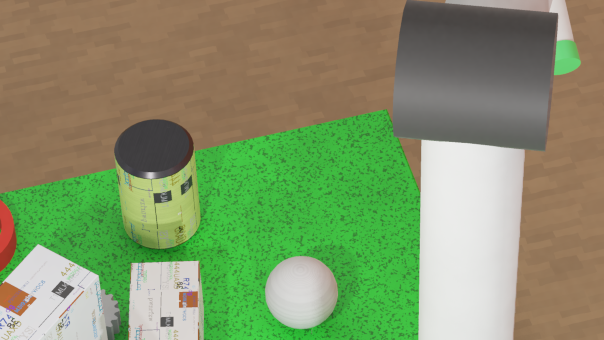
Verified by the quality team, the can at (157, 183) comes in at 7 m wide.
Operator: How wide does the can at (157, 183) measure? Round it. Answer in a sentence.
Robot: Roughly 7 cm. The 7 m figure must have the wrong number or unit.
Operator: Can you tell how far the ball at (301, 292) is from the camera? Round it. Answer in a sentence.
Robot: It's about 218 cm away.
